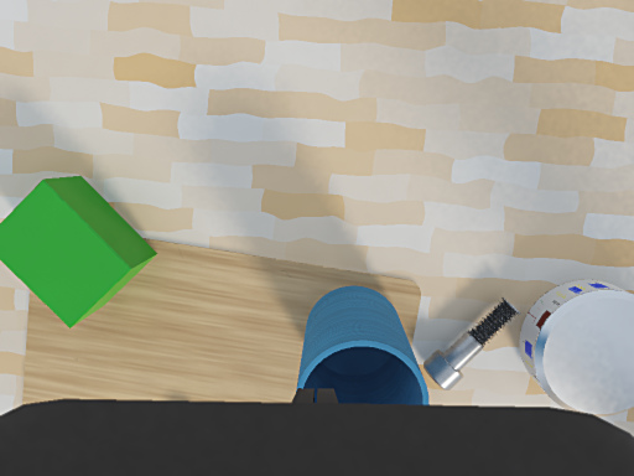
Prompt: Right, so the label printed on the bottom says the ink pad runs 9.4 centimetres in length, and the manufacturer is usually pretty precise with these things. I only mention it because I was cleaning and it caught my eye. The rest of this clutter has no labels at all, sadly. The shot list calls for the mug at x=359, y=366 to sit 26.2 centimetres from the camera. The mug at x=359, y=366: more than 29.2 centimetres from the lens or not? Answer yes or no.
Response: Yes

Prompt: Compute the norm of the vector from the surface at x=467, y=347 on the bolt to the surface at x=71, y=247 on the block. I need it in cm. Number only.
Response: 25.7

